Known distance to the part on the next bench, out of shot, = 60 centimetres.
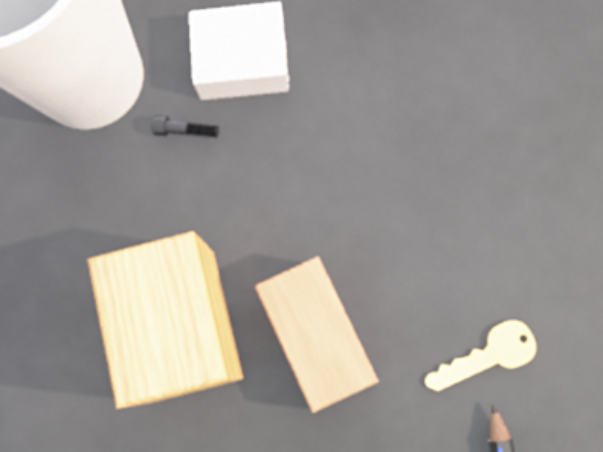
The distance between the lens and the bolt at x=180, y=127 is 31 centimetres.
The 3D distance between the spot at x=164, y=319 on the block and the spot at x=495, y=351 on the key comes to 14 centimetres.
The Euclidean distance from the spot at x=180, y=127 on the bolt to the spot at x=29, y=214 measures 8 centimetres.
